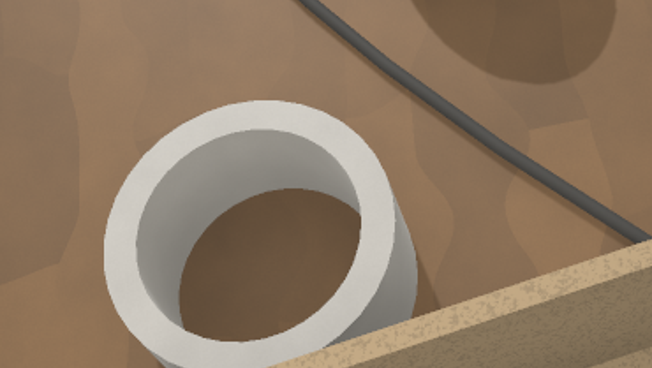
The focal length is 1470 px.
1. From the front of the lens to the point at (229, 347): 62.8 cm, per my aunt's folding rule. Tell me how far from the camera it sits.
62.8 cm
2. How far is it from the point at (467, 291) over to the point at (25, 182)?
23.7 cm
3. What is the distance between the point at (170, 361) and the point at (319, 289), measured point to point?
9.7 cm
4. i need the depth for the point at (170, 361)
63.1 cm
